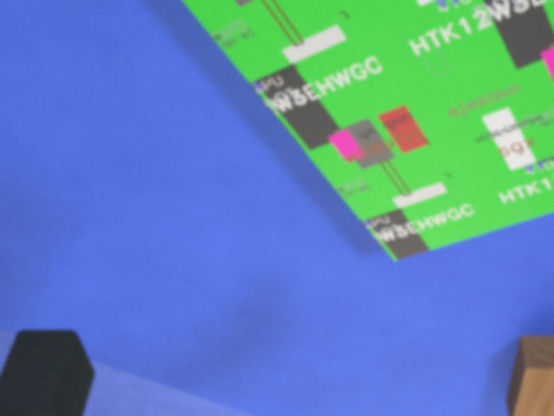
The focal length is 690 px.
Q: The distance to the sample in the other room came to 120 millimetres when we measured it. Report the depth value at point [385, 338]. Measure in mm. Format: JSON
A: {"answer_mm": 352}
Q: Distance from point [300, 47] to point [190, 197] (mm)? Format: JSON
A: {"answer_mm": 103}
